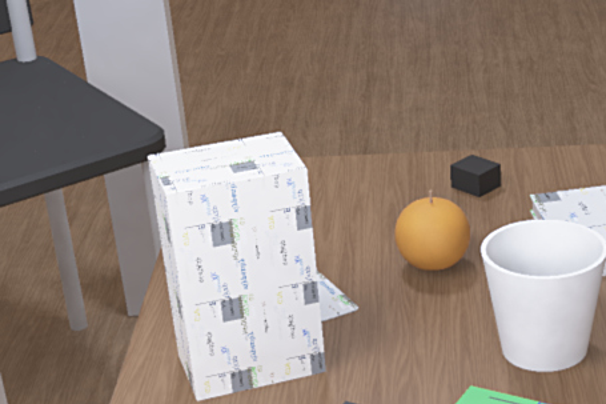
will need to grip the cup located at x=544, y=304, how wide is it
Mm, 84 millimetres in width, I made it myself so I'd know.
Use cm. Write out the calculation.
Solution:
True size ≈ 8.4 cm (given)
So the width is 8.4 cm.
